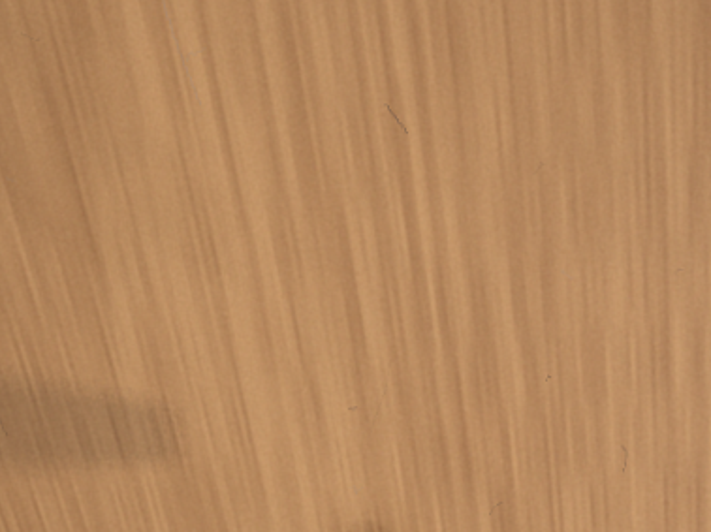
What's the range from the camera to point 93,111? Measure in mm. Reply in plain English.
The depth at point 93,111 is 144 mm.
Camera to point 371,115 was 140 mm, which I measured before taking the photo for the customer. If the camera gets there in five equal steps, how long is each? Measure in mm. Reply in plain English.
That would be 28 mm.
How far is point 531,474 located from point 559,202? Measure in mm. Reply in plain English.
The 3D distance between point 531,474 and point 559,202 comes to 66 mm.
